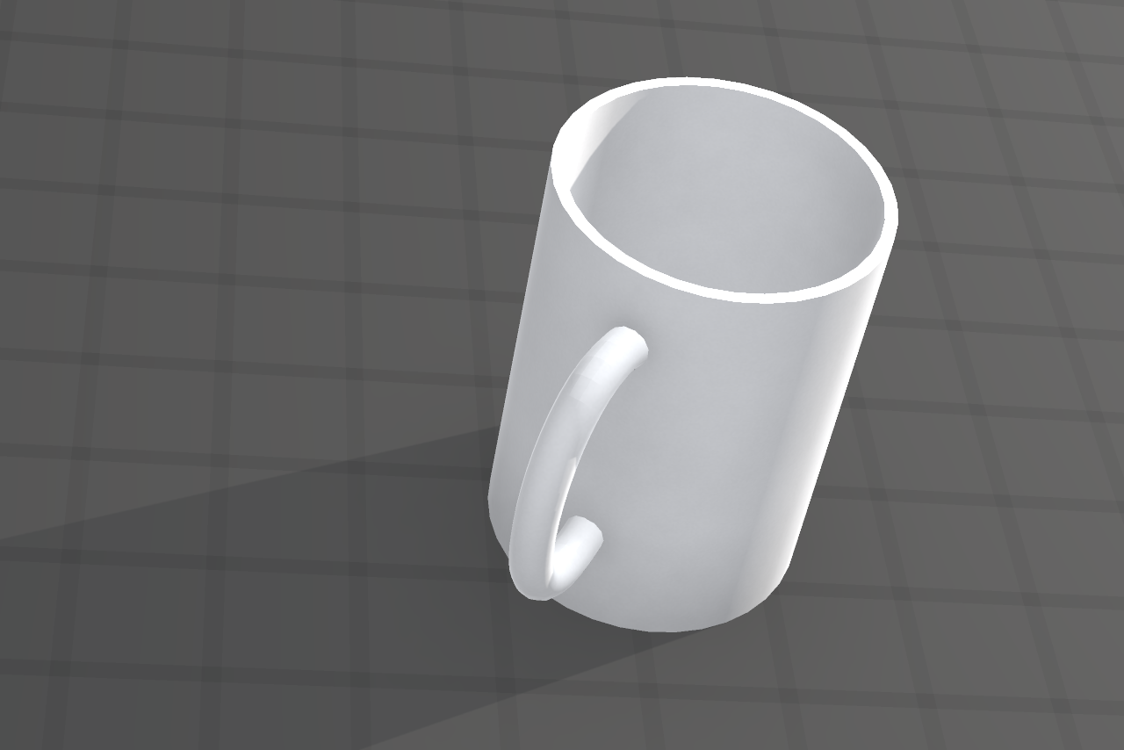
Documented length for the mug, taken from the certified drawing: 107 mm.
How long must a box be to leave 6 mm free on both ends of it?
119 mm
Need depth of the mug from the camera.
418 mm
